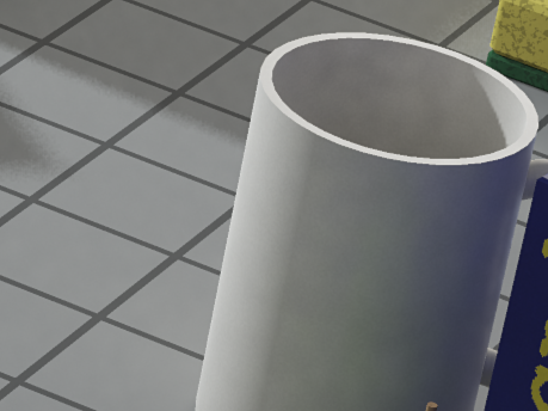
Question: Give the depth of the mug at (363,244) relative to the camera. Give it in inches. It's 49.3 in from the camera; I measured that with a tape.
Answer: 49.3

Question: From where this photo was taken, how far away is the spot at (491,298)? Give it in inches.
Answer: 50.5

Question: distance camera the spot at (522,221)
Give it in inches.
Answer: 57.6

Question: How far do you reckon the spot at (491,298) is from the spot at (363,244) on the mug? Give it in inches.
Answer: 2

